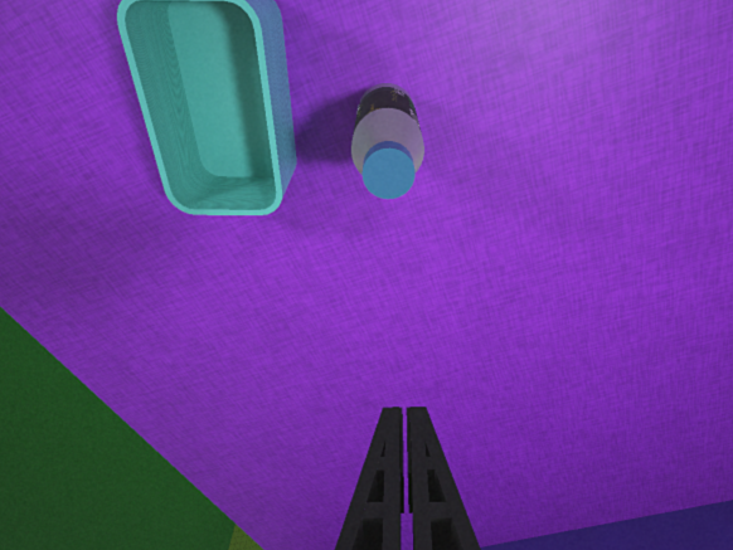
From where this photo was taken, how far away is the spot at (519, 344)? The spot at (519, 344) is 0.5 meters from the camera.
0.5 meters
